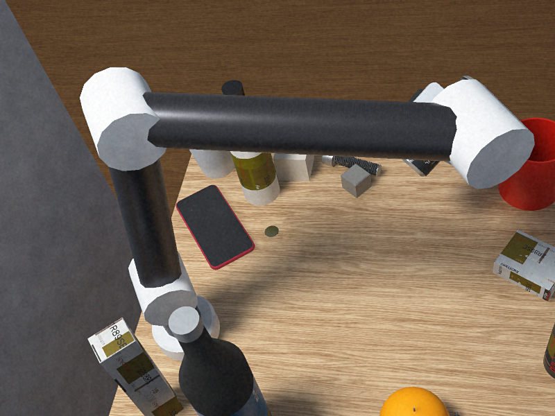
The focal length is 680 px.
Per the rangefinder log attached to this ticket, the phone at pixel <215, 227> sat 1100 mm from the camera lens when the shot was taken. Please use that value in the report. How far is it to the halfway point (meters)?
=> 0.55 m
